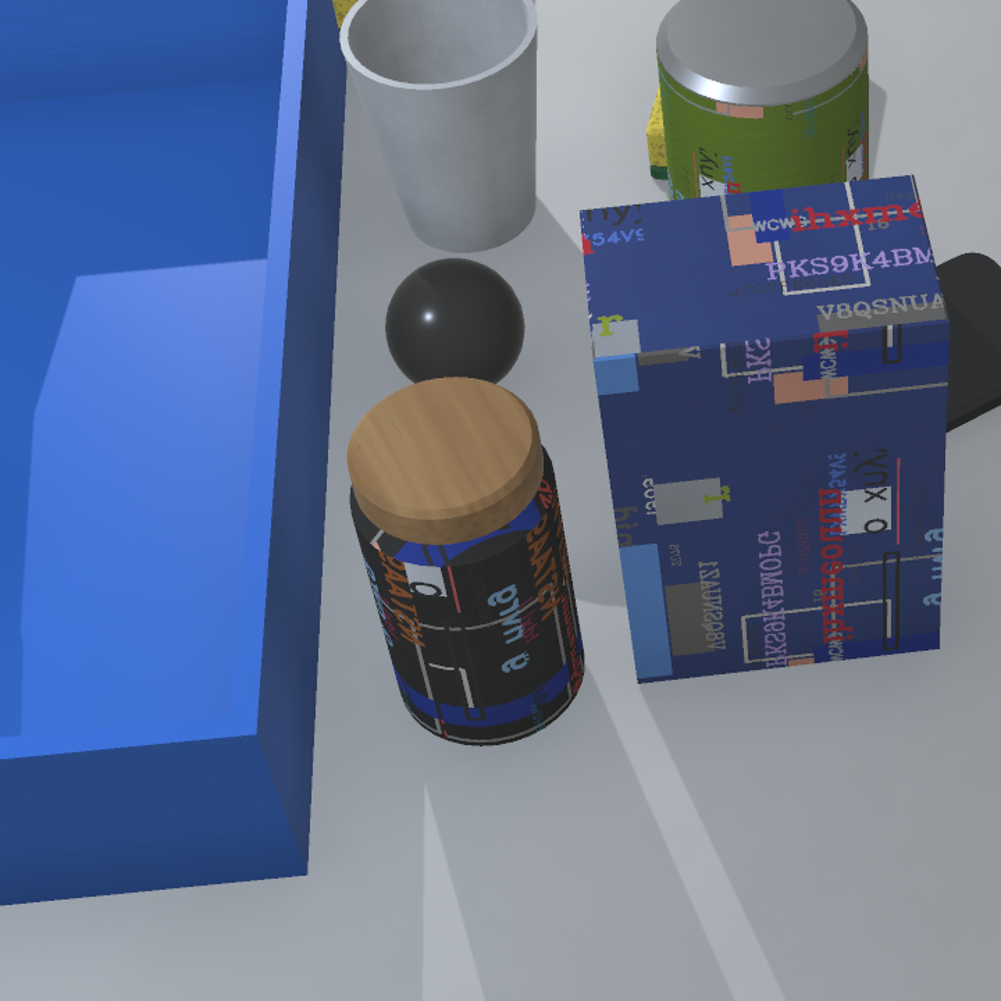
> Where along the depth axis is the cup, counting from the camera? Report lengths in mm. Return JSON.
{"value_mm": 817}
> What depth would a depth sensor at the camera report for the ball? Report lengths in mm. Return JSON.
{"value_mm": 786}
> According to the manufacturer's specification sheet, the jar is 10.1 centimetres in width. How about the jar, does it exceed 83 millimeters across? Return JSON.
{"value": true}
